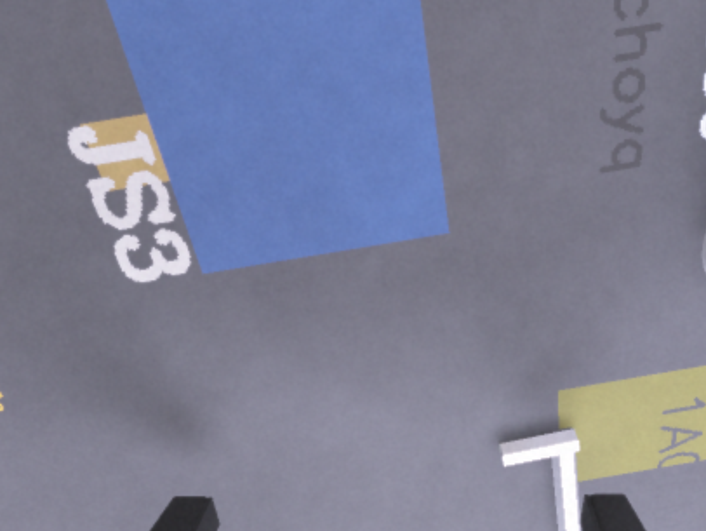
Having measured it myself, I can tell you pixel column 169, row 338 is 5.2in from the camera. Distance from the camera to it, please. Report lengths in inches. 5.2
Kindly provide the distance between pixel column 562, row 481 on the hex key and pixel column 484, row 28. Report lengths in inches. 4.5
